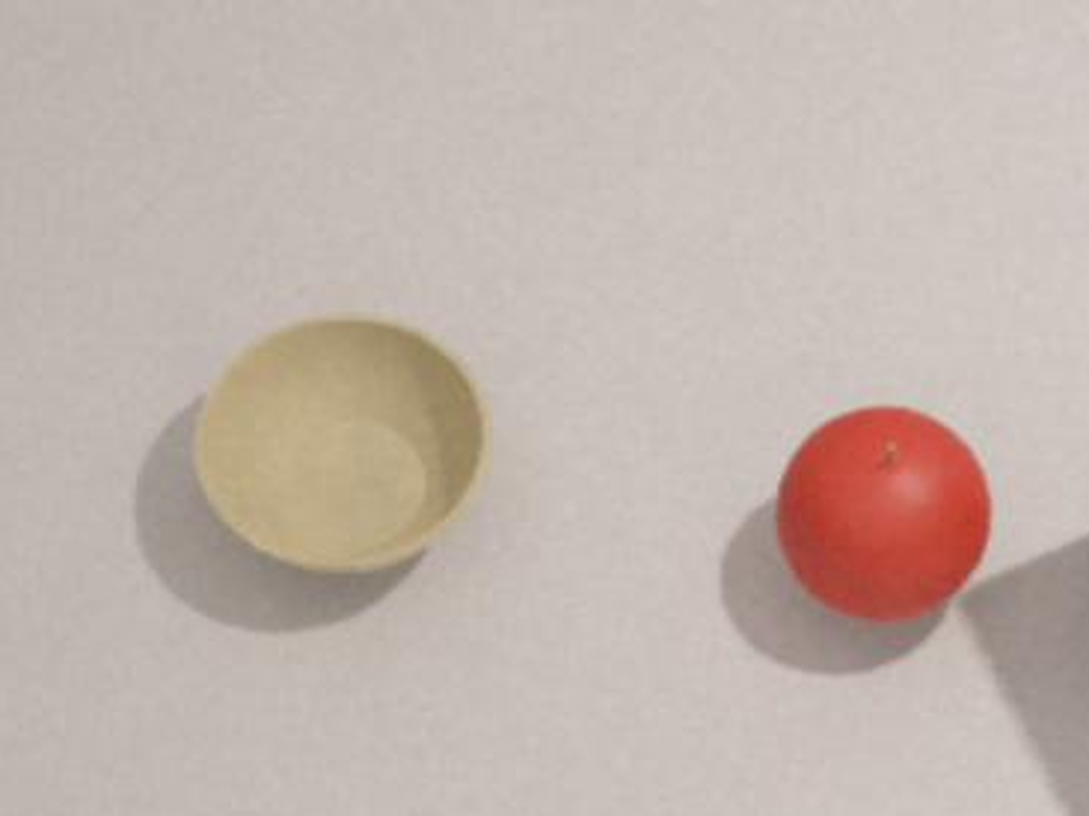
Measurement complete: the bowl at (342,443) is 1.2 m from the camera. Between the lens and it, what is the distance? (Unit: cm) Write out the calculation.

Depth ≈ 120.0 cm, as given
No estimate is needed, so the answer is 120.0 cm.
